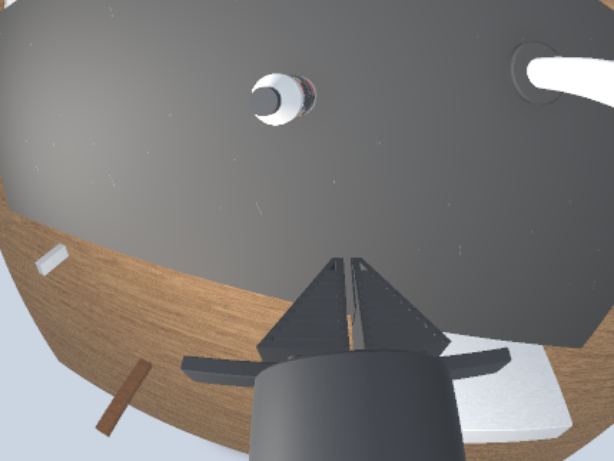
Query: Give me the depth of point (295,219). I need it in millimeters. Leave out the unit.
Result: 471
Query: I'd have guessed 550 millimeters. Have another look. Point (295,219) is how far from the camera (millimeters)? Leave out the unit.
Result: 471
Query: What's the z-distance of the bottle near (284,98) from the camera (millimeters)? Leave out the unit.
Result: 285
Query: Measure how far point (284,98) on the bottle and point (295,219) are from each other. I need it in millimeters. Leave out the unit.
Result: 220
